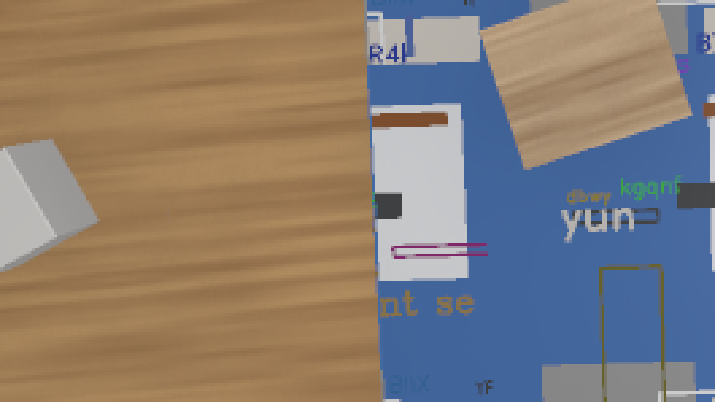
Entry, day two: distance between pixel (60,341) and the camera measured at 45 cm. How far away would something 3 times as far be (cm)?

135 cm

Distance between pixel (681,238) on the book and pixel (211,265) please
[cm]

about 18.9 cm

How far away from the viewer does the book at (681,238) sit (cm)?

about 38.5 cm

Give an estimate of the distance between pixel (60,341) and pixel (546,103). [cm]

about 23.6 cm

